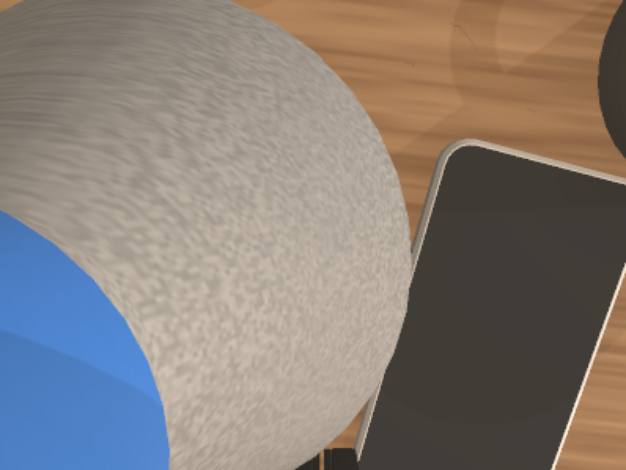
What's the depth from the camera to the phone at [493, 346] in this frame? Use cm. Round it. approximately 20 centimeters
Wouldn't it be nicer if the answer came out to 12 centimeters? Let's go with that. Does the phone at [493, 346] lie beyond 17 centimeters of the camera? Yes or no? yes
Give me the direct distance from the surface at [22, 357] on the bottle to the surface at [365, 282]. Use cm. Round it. approximately 4 centimeters
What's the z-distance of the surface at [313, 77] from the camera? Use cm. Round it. approximately 7 centimeters
